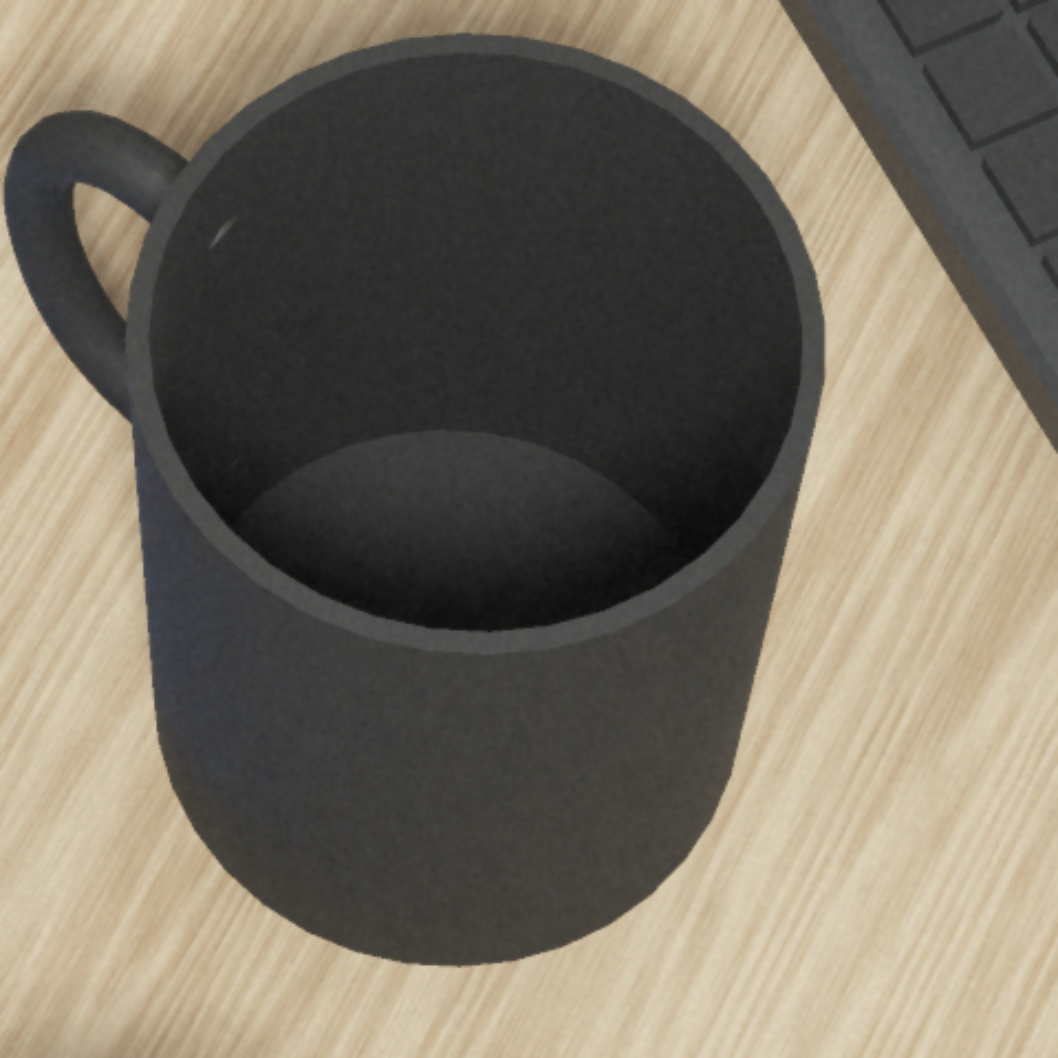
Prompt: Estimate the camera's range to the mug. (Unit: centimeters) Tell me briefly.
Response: It's about 66 cm away.

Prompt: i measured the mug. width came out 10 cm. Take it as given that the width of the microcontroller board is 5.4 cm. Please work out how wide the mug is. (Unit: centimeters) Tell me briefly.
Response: 10 cm

